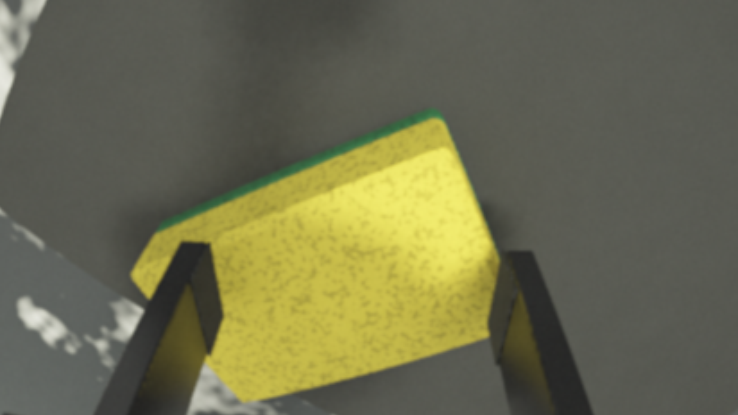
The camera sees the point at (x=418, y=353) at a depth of 0.138 m.
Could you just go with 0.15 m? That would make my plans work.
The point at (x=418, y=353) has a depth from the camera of 0.138 m.
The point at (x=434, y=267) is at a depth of 0.122 m.
